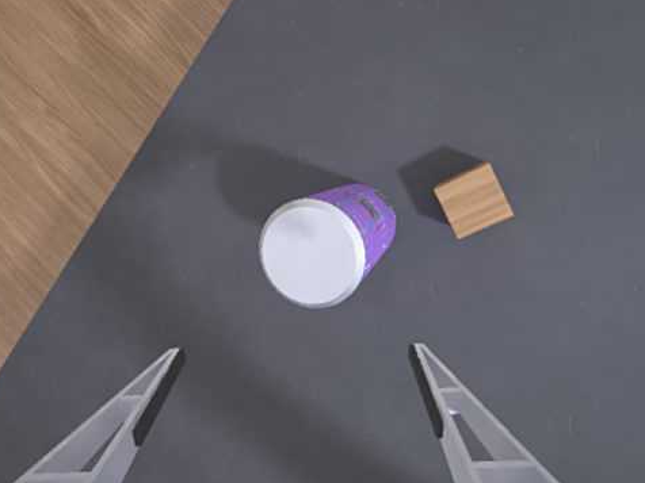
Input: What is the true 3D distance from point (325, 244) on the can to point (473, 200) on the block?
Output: Estimated: 4.5 inches.
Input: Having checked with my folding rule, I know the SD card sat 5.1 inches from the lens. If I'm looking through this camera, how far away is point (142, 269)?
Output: 17.2 inches or so.
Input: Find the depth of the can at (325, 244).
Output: Looks like 9.2 inches.
